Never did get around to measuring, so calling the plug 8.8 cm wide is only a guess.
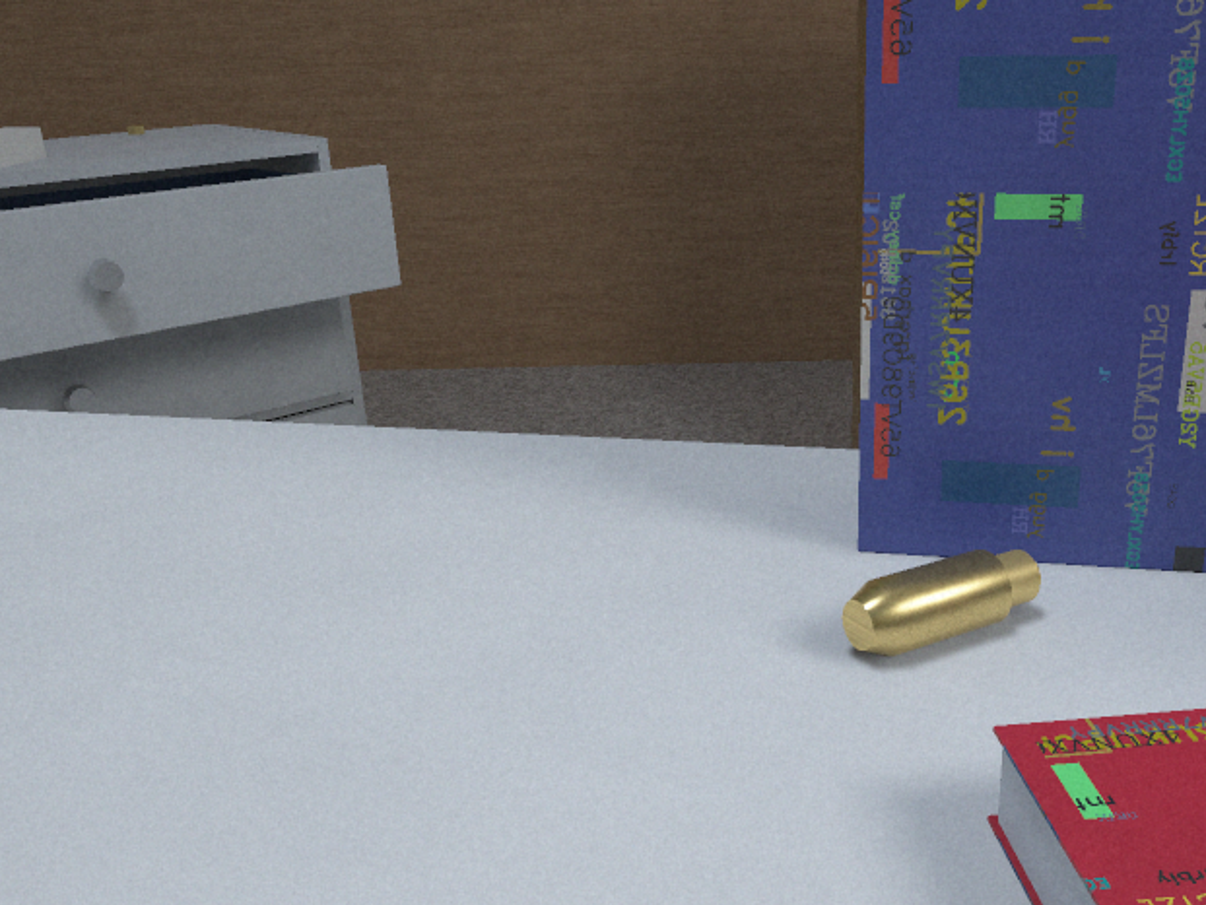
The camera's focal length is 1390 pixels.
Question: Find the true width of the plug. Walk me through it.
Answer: Distance from the camera ~ 33.3 cm
Opposite edges: (930, 563), (953, 635)
Span in the image = sqrt((953 - 930)**2 + (635 - 563)**2) = 76 px
Physical span = distance from the camera * span in the image / focal length = 33.3 * 76 / 1390 = 1.8 cm
